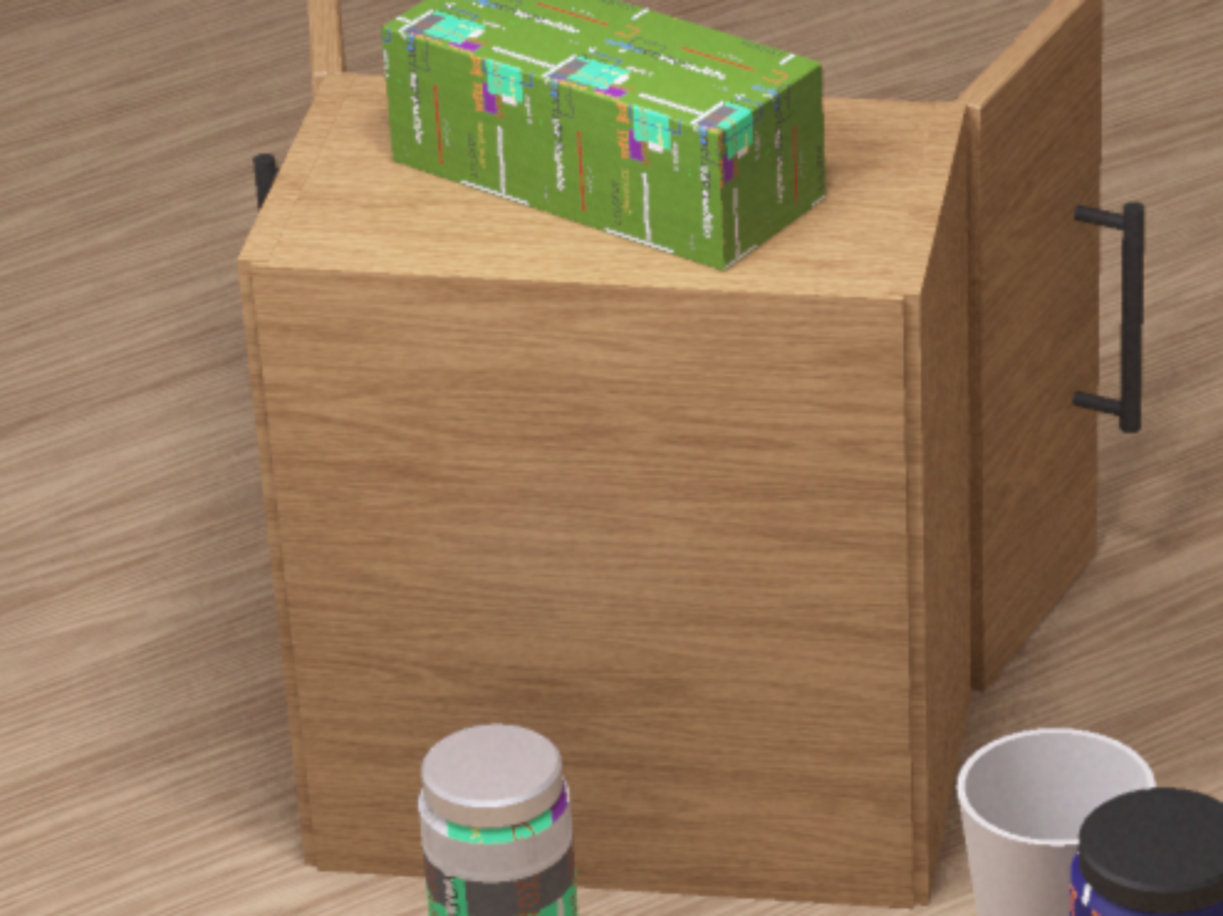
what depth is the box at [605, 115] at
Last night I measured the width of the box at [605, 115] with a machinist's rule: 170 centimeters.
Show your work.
170 centimeters can't be right, so I'll go by the picture.
Real span ≈ 9.9 cm
Opposite edges: (571, 219), (635, 9)
Apparent span = √((635 − 571)² + (219 − 9)²) = 220 px
Focal length ≈ 4720 px
Distance from the camera = focal length × real span / apparent span = 4720 × 9.9 / 220 = 212.4 cm
